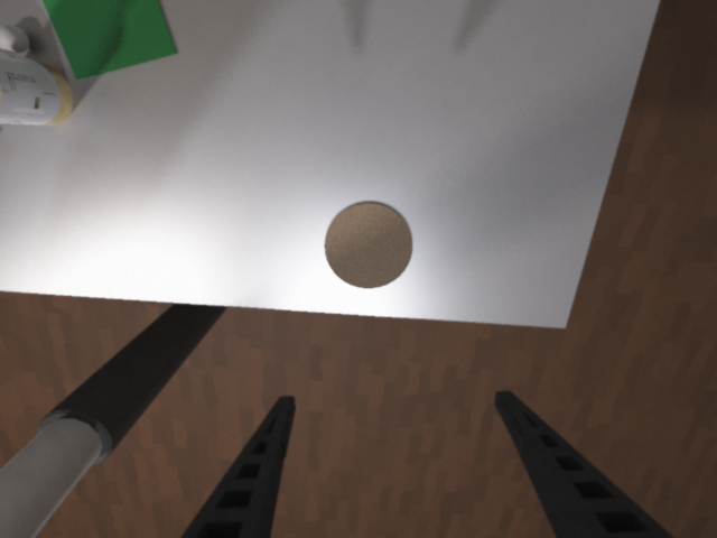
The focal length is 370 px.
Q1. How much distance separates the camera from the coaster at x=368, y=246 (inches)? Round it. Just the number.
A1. 15

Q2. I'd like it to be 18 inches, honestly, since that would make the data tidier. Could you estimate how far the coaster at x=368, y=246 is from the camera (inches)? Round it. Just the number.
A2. 15

